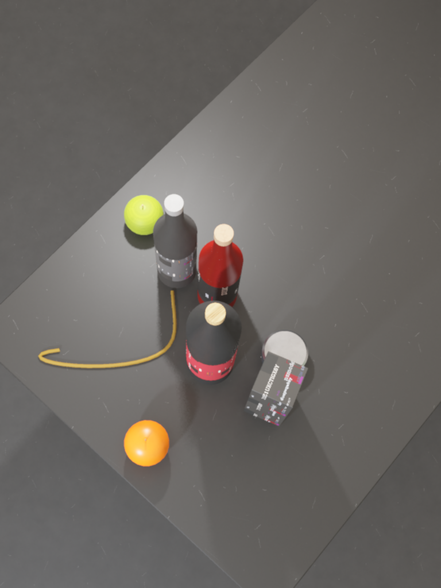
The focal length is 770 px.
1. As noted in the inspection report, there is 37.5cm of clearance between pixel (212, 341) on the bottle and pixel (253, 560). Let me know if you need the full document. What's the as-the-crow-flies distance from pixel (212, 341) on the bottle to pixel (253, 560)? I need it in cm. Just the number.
37.5
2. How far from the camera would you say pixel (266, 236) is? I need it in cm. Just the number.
136.4
